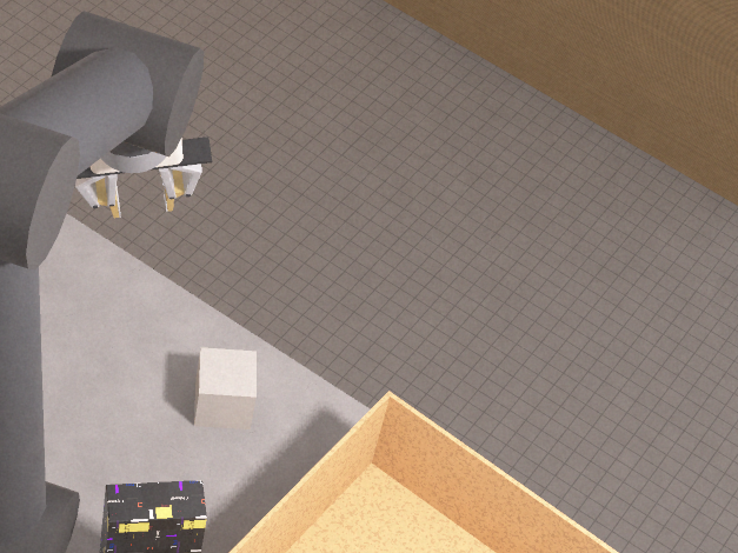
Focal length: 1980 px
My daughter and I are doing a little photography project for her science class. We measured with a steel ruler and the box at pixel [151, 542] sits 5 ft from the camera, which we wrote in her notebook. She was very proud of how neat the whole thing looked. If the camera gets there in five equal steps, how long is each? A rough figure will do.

1 ft

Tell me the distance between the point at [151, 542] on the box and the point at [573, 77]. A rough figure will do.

Approx. 6 ft

